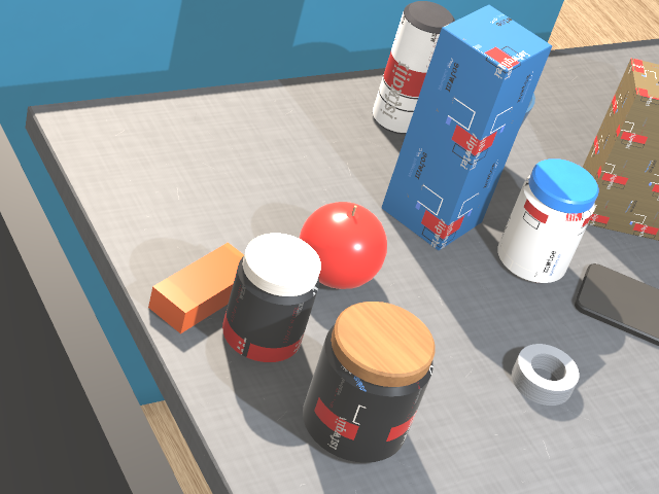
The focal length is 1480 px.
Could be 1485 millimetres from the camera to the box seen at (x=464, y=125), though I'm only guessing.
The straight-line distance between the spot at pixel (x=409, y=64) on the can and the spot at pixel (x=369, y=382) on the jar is 449 millimetres.
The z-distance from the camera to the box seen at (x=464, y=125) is 1315 millimetres.
